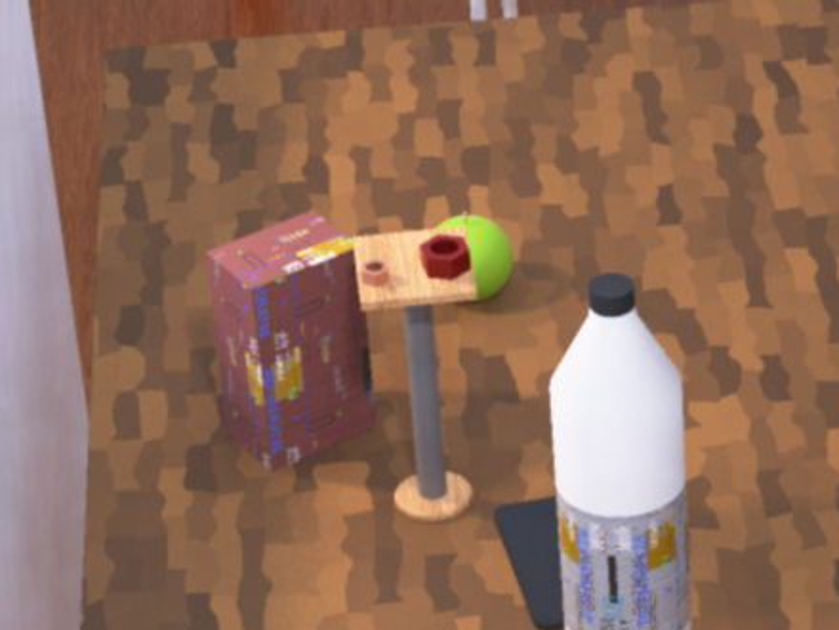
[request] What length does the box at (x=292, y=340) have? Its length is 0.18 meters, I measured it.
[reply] 0.18 meters
